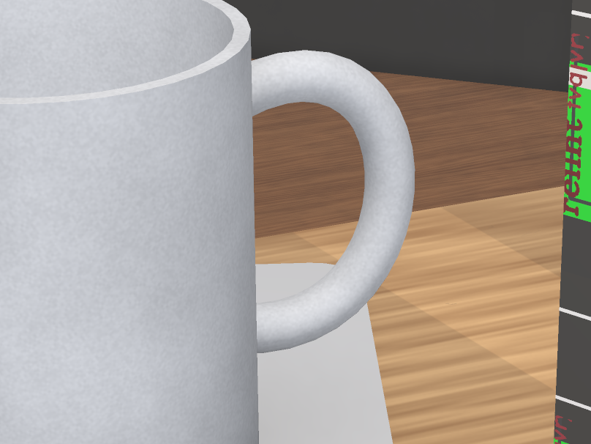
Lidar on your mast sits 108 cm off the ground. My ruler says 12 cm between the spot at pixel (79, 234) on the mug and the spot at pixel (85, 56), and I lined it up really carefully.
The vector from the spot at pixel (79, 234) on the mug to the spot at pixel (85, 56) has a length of 12 cm.
